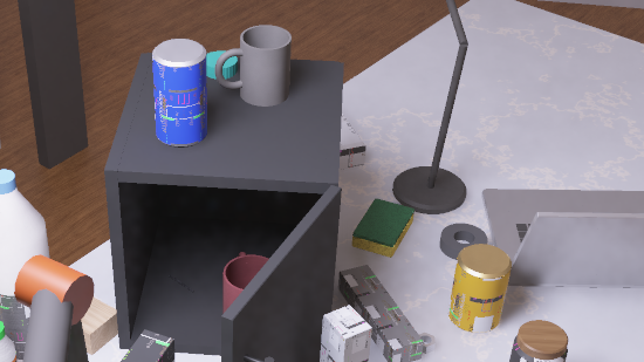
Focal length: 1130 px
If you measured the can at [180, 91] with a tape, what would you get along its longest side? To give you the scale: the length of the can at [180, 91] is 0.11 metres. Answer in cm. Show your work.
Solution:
Physical size = 11.0 cm, as given
There's nothing to calculate: the length is 11.0 cm.
